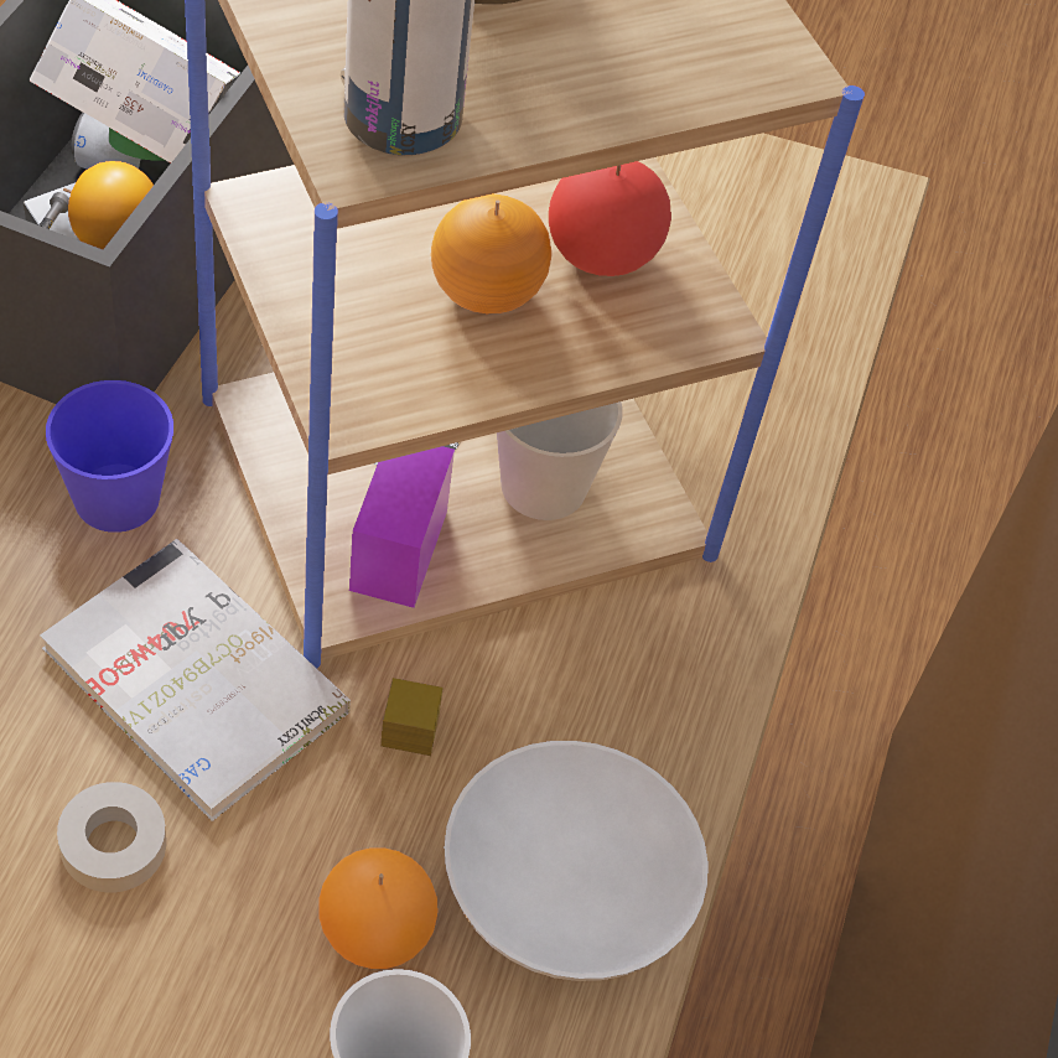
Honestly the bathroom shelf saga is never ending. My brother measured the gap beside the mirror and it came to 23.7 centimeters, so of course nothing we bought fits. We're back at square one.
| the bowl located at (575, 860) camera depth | 120.5 centimeters. |
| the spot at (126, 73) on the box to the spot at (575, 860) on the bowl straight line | 61.8 centimeters. |
